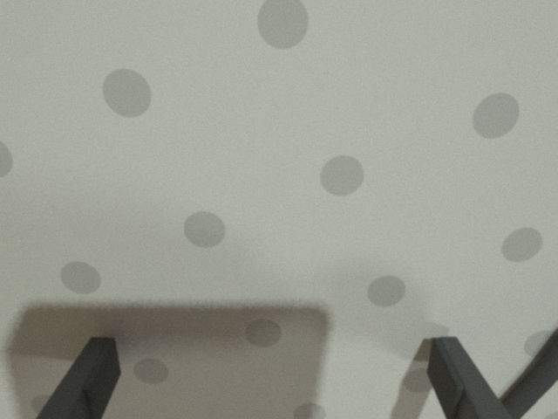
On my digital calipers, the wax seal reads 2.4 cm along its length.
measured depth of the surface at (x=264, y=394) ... 11 cm
